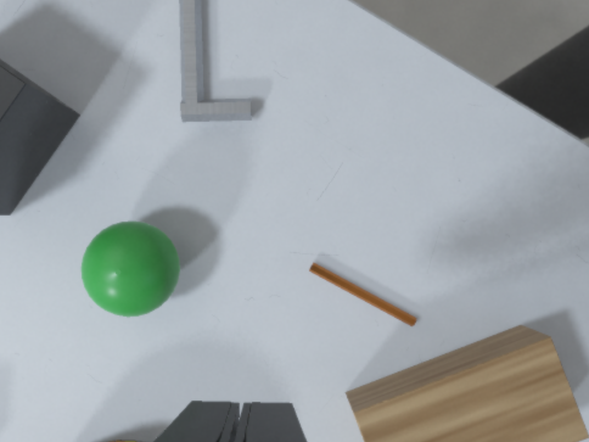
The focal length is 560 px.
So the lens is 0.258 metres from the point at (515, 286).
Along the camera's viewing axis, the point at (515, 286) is 0.258 metres out.
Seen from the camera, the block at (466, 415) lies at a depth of 0.228 metres.
